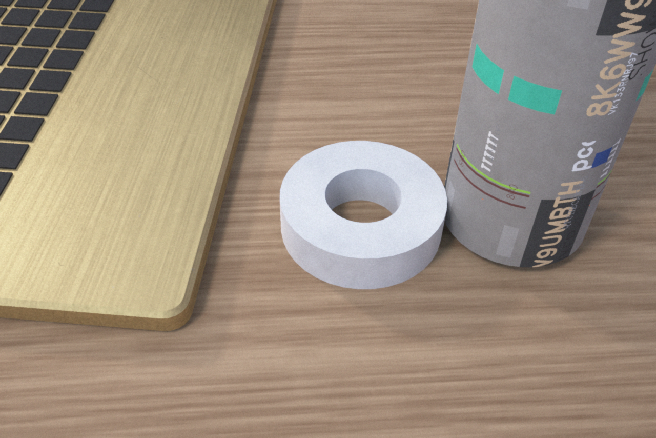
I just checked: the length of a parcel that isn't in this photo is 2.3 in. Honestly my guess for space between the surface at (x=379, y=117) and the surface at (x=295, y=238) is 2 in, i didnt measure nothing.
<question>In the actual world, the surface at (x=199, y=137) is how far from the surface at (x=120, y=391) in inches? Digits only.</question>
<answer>5</answer>
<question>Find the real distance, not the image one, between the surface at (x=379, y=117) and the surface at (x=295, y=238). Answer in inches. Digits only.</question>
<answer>4.2</answer>
